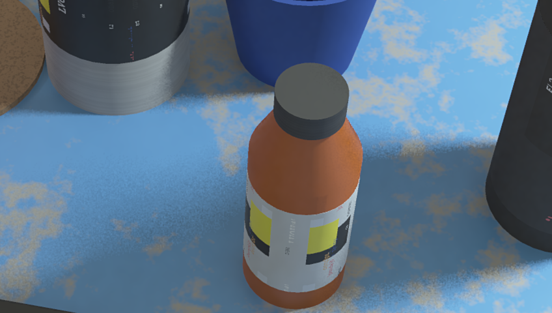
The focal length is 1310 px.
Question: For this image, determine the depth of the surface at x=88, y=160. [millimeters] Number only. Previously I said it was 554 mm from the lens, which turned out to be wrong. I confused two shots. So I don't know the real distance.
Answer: 659

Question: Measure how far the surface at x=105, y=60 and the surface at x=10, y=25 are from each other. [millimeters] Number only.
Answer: 90

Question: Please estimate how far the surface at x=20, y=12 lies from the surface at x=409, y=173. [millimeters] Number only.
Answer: 229

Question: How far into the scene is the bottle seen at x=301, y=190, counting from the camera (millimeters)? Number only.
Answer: 540

